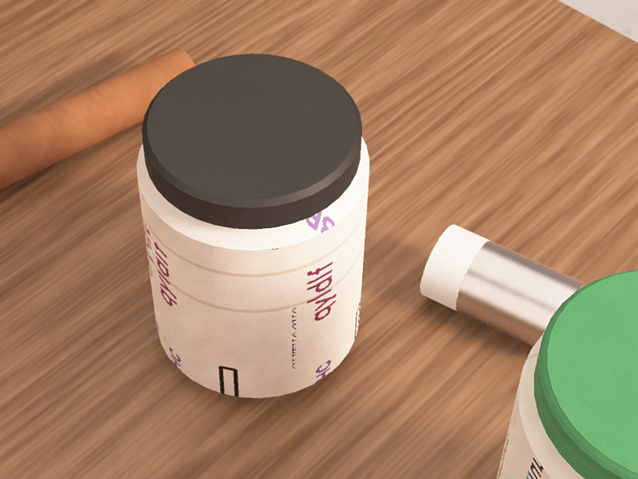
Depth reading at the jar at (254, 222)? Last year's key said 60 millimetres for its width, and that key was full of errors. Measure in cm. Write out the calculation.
Real span ≈ 8.2 cm
Endpoints: (143, 225), (364, 225)
Span in the image = 364 − 143 = 221 px
Focal length ≈ 1270 px
Depth = focal length × real span ÷ span in the image = 1270 × 8.2 ÷ 221 = 47.1 cm
